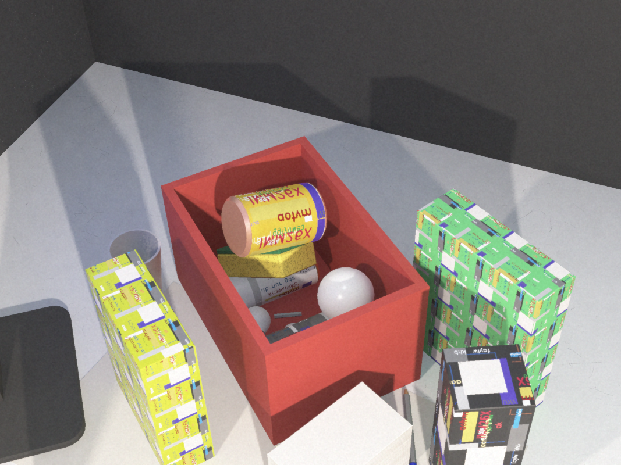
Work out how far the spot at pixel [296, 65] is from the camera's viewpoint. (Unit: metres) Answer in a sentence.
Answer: Measured from the camera, the spot at pixel [296, 65] is 1.463 m away.
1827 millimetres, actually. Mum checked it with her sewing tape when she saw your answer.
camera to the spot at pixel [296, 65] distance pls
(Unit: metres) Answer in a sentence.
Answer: The scene depth at the spot at pixel [296, 65] is 1.827 m.
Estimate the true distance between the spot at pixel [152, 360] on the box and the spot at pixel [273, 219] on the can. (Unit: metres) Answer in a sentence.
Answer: Taking depth into account, the spot at pixel [152, 360] on the box and the spot at pixel [273, 219] on the can are 0.312 m apart.
